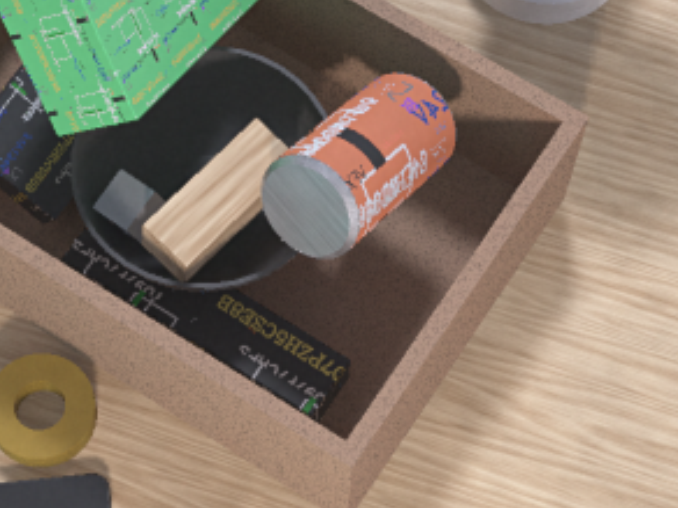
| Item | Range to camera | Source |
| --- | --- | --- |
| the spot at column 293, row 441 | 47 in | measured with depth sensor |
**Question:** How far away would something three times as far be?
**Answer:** 141 in

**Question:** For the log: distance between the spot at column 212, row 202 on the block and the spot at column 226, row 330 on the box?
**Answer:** 3.6 in

